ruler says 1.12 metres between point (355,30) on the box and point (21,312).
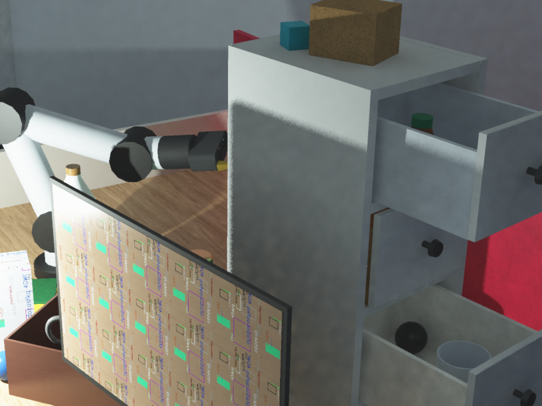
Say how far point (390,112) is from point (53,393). 0.98 metres.
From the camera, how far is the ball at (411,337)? 2.01 metres.
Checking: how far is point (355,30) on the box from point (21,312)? 1.12 metres.
